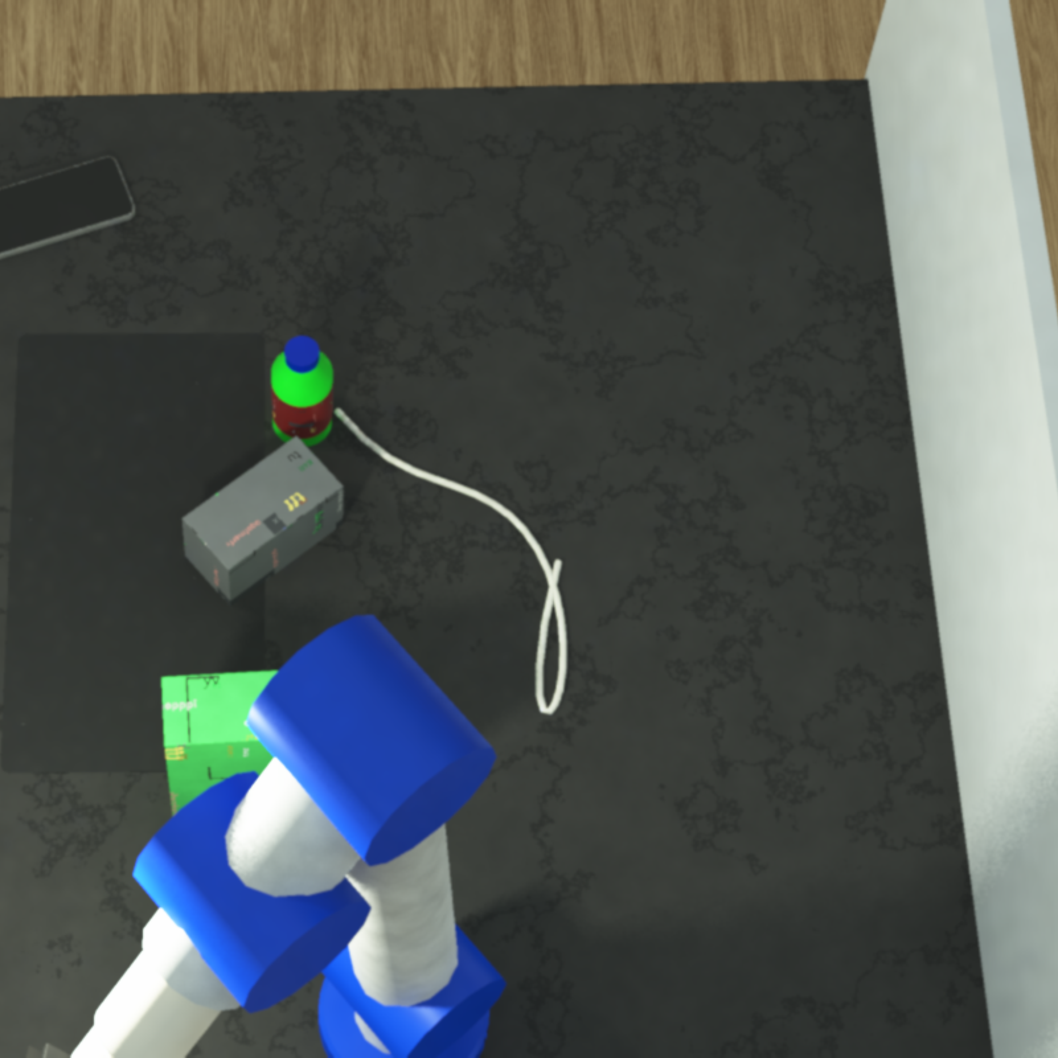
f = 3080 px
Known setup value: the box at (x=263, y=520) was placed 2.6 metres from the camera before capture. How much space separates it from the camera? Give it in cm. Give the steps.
Distance from the camera ~ 260.0 cm (as stated)
Answer: 260.0 cm
